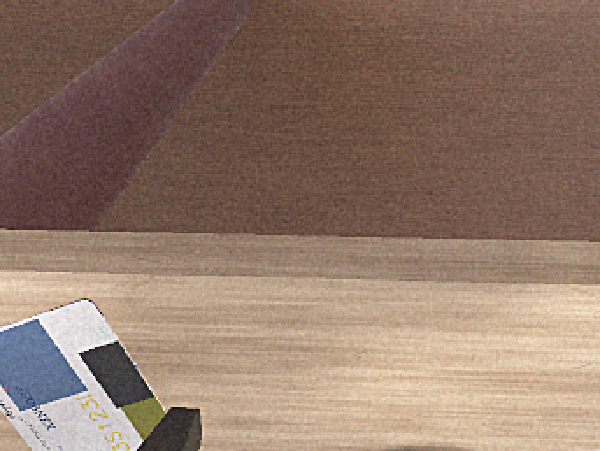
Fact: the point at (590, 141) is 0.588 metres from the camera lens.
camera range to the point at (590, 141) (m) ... 0.588
